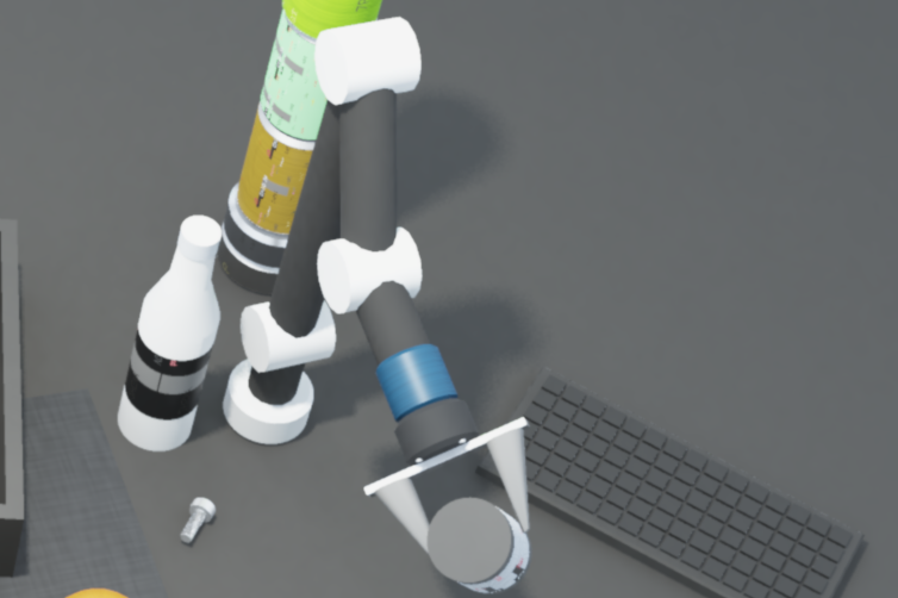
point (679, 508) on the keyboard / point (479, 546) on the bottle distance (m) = 0.43
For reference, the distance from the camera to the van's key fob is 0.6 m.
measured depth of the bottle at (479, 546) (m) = 2.09
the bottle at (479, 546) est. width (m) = 0.06
